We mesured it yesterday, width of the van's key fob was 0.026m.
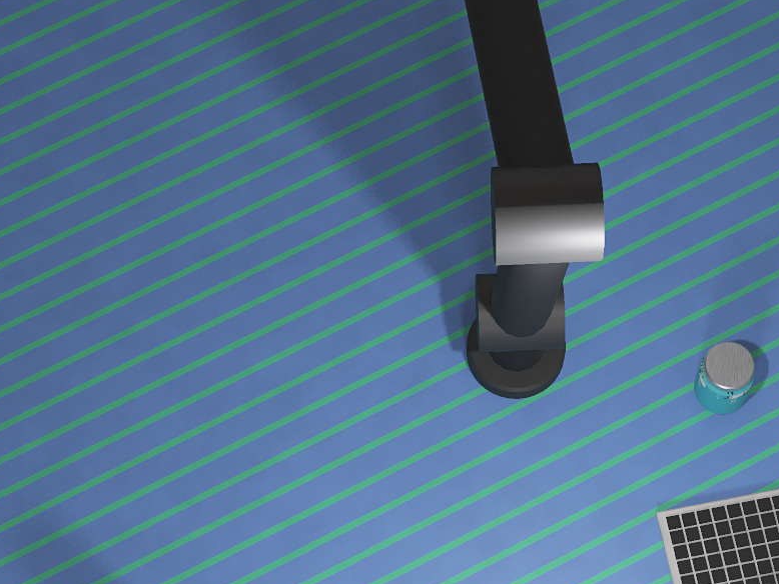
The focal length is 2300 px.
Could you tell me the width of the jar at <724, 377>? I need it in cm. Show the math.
Depth ~ 279.2 cm
Opposite edges: (699, 369), (750, 386)
Size in pixels = sqrt((750 - 699)**2 + (386 - 369)**2) = 54 px
Physical size = depth * size in pixels / focal length = 279.2 * 54 / 2300 = 6.6 cm
